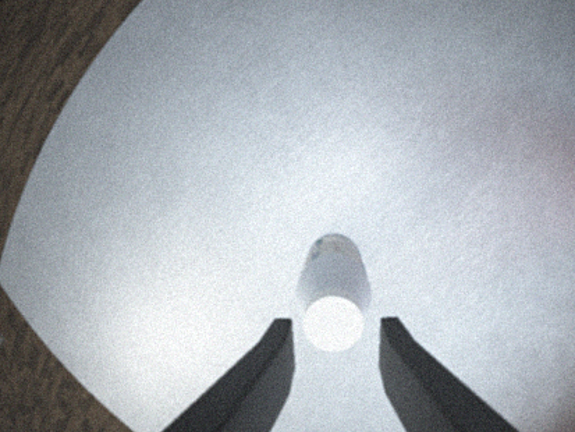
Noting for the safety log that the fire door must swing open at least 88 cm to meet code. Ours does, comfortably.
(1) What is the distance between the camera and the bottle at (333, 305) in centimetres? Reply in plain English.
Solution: That's 15 cm.
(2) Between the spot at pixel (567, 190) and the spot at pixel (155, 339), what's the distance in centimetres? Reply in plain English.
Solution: I'd say 46 cm.
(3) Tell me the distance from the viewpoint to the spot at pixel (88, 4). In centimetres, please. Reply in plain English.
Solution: The depth is 98 cm.
